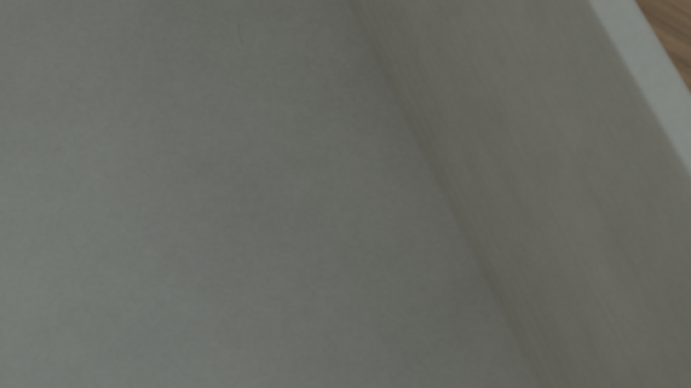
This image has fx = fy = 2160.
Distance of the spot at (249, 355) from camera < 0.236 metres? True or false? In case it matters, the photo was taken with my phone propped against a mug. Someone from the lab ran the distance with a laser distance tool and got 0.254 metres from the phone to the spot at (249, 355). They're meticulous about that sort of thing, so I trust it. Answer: False
